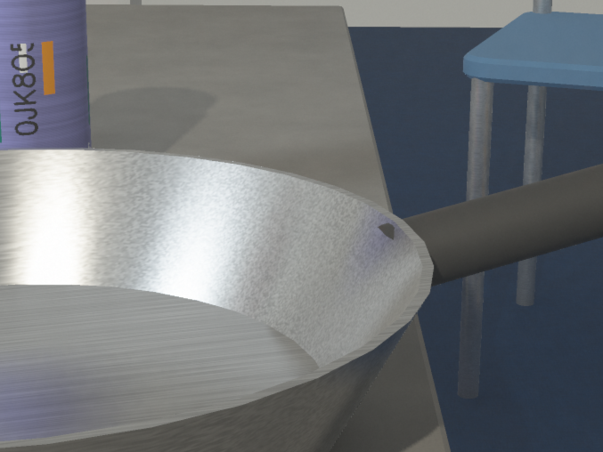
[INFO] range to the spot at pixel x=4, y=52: 54 cm
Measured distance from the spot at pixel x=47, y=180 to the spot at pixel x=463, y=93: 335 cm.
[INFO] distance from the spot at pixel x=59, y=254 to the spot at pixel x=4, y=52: 9 cm
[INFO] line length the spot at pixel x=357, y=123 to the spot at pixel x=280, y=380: 35 cm
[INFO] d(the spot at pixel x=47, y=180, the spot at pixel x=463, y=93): 335 cm
